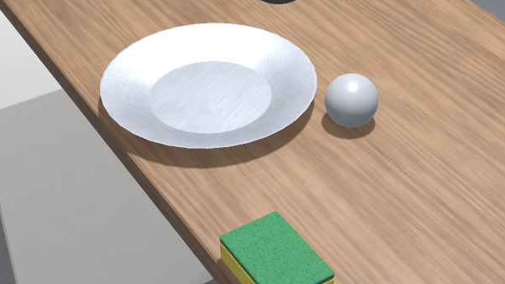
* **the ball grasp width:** 5.4 centimeters
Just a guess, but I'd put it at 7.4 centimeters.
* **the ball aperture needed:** 5.4 centimeters
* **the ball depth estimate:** 99.6 centimeters
